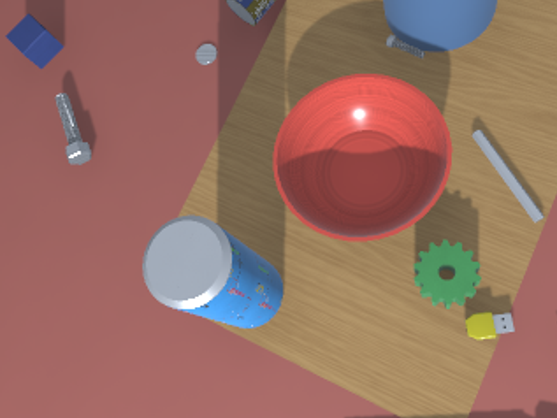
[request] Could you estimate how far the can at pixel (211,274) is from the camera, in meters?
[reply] 0.336 m.
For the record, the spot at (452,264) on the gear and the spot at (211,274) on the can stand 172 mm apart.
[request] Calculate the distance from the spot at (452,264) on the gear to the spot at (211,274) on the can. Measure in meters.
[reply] 0.172 m.
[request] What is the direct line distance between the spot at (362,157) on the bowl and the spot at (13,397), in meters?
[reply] 0.332 m.
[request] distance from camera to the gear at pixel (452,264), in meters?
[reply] 0.416 m.
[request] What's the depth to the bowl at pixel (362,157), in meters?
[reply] 0.47 m.
